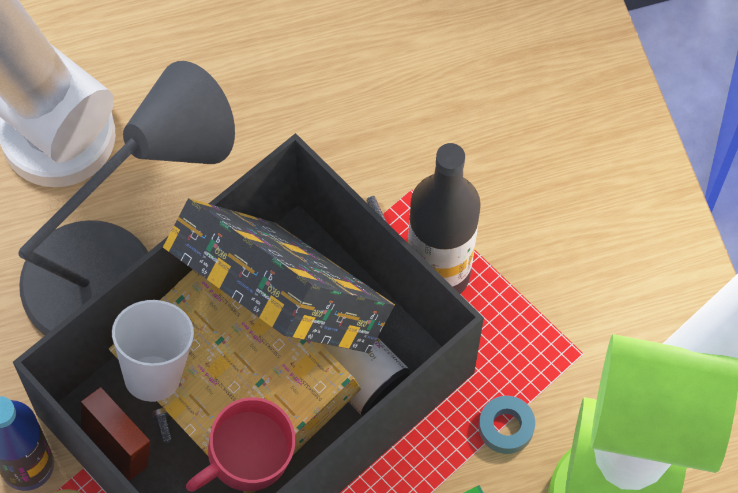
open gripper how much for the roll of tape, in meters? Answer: 0.06 meters
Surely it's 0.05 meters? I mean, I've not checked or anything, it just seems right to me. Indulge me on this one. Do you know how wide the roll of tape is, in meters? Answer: 0.06 meters
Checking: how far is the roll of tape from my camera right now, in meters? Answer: 2.15 meters
